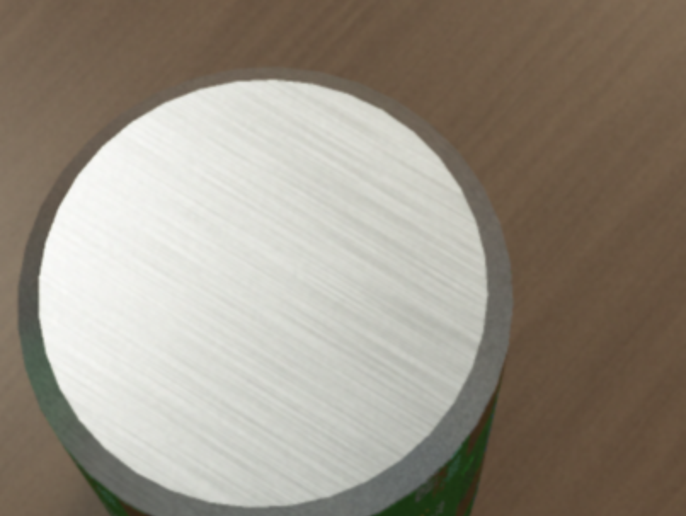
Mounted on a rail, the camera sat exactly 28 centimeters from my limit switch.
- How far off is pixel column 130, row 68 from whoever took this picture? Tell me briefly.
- Close to 41.7 centimeters.
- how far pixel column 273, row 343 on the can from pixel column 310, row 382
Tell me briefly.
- About 0.8 centimeters.
